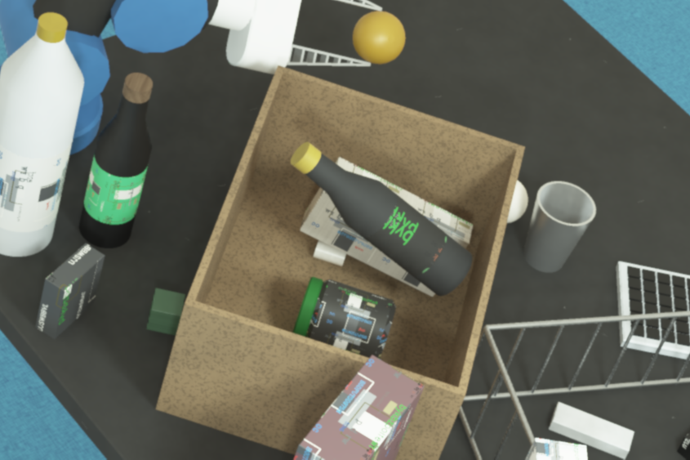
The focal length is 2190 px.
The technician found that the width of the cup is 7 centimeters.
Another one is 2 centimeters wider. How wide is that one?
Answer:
9 centimeters
